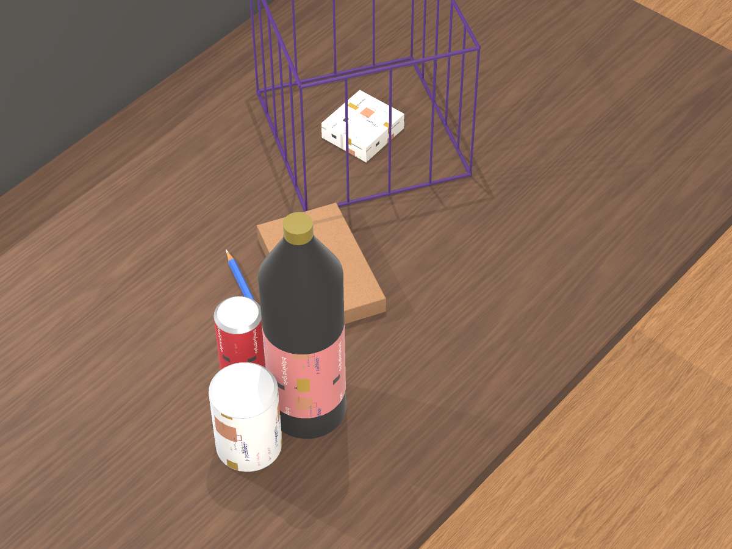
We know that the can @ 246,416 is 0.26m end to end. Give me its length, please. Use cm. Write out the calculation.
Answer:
Physical span ≈ 26.0 cm (from the question)
No estimate is needed, so the answer is 26.0 cm.
